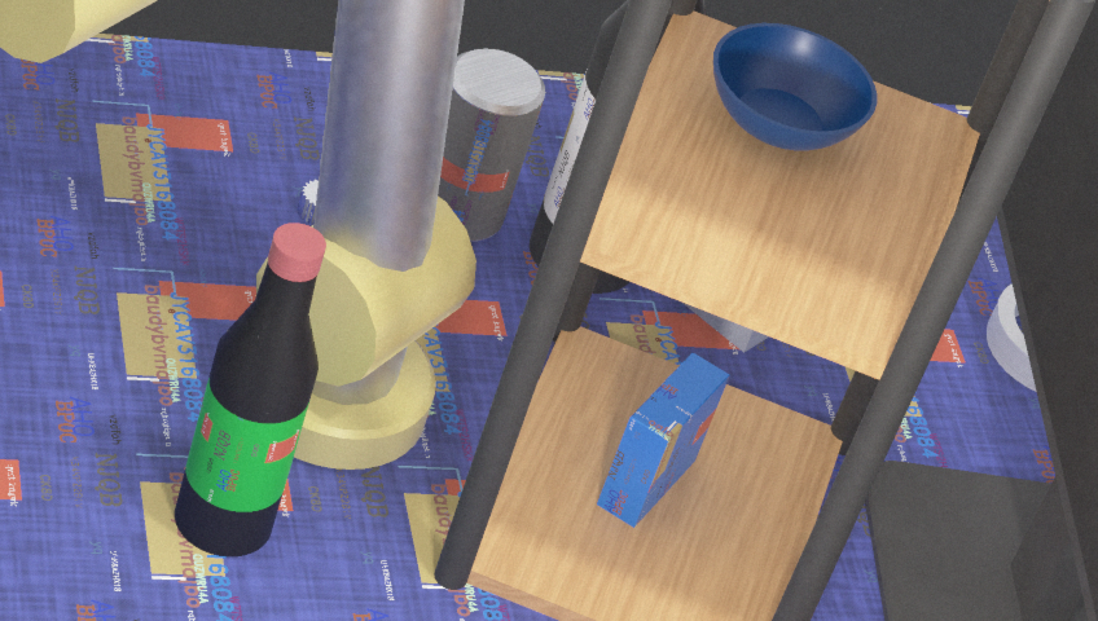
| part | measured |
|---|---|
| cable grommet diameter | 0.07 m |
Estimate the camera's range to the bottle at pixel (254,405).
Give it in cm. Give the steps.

Actual size ≈ 5.9 cm
Edges: (210, 375), (308, 403)
Apparent size = √((308 - 210)² + (403 - 375)²) = 102 px
Focal length ≈ 3310 px
Distance from the camera = focal length × actual size / apparent size = 3310 × 5.9 / 102 = 191.5 cm
